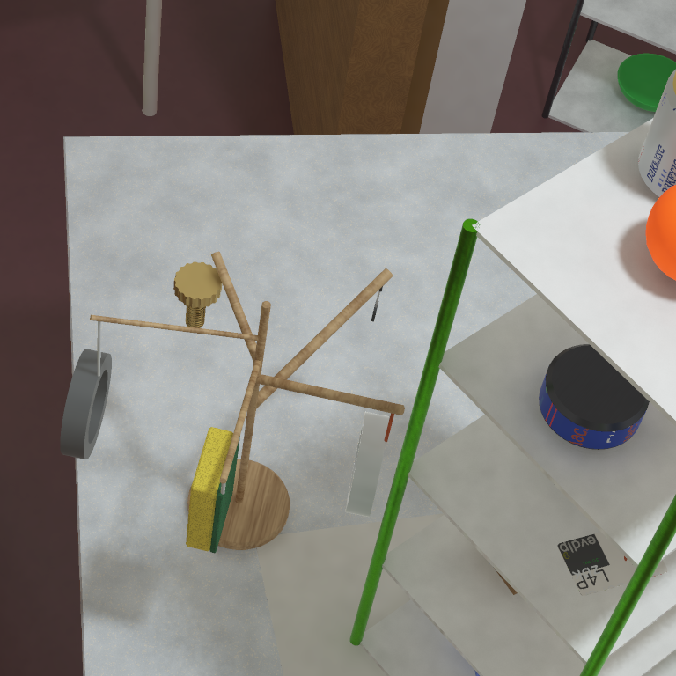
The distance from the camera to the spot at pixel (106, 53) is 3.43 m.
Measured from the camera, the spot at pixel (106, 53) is 3.43 m away.
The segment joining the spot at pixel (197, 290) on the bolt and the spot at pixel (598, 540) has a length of 0.47 m.
